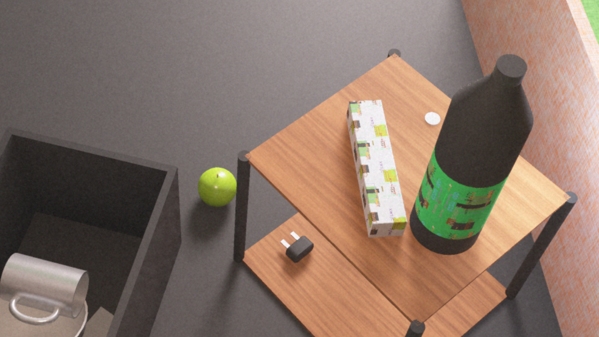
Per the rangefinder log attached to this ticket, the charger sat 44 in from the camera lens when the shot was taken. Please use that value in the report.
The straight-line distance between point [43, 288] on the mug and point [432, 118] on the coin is 18.1 in.
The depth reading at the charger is 44 in.
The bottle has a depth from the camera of 29.6 in.
